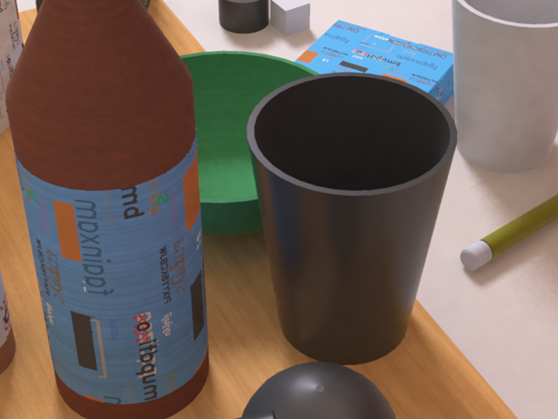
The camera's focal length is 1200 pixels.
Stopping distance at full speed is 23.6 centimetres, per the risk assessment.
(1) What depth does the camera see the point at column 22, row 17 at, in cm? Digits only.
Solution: 79.1
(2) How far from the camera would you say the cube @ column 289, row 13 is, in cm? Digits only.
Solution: 76.3
